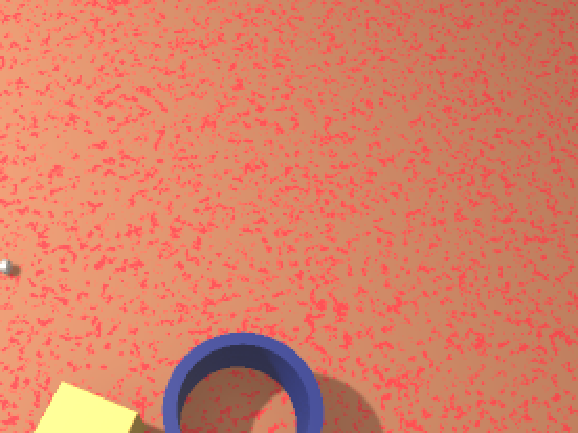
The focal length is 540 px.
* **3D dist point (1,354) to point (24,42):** 0.274m
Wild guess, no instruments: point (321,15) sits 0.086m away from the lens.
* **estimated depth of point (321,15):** 0.538m
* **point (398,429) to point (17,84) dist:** 0.396m
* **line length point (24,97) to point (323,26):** 0.266m
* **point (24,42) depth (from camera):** 0.474m
